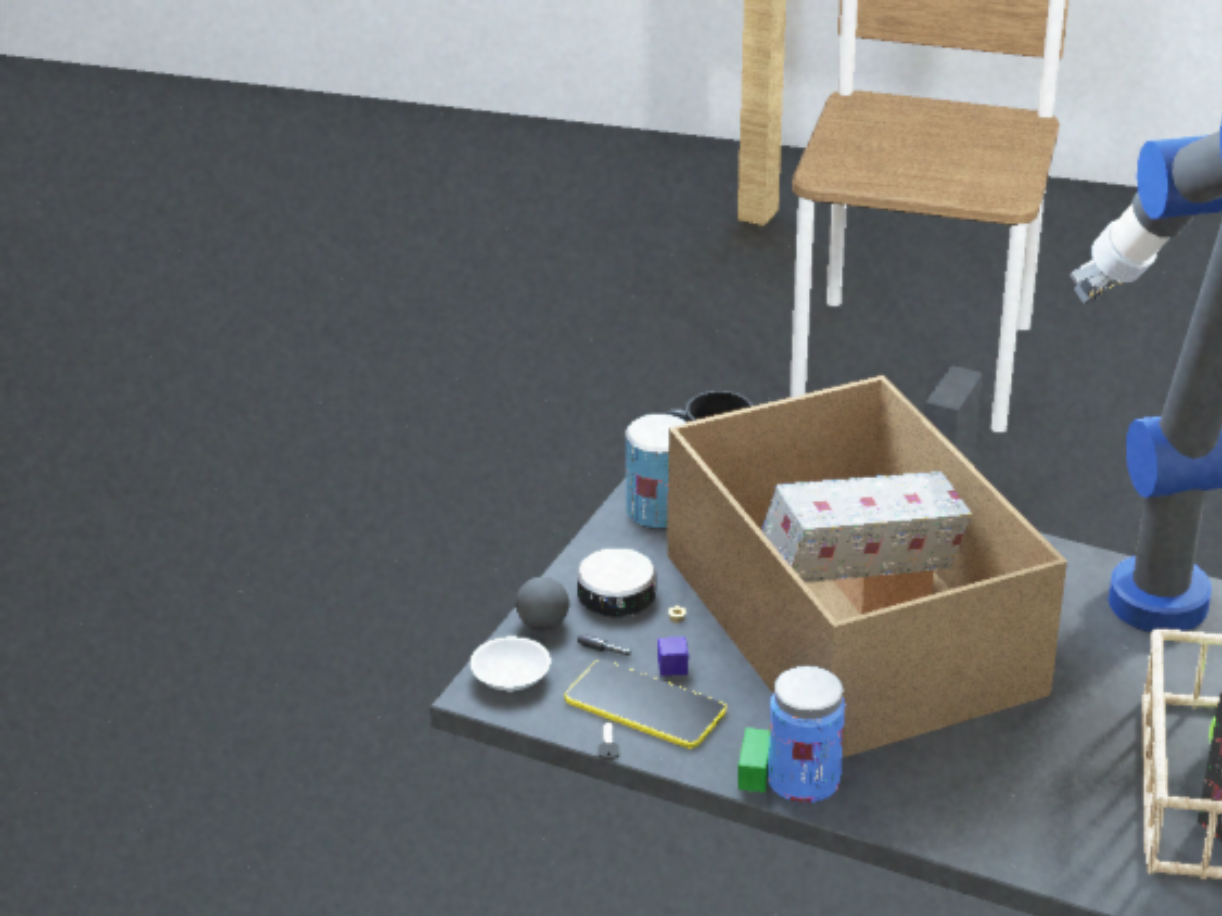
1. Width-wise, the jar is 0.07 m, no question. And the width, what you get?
0.07 m
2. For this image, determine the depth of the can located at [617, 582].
2.78 m
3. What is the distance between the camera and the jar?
2.48 m
